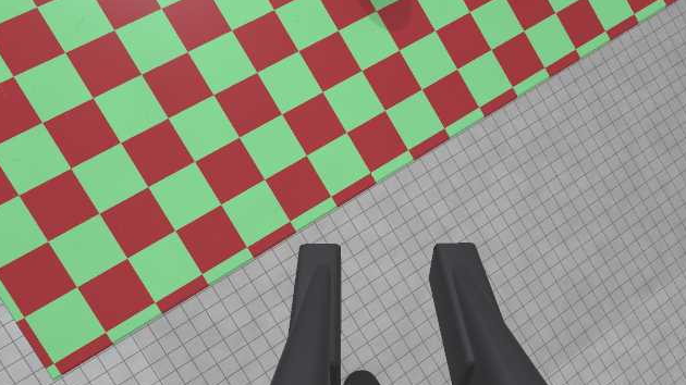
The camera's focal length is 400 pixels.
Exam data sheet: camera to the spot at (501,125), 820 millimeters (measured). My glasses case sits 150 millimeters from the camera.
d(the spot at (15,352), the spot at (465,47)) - 794 millimeters.
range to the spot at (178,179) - 256 millimeters.
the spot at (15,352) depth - 642 millimeters.
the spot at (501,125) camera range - 820 millimeters.
